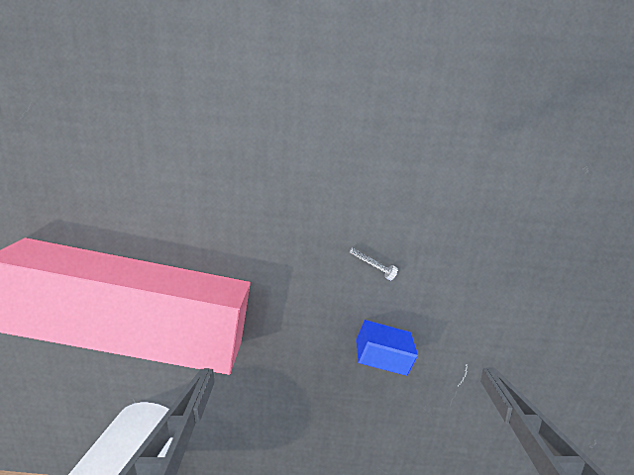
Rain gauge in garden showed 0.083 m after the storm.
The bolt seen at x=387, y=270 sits 0.238 m from the camera.
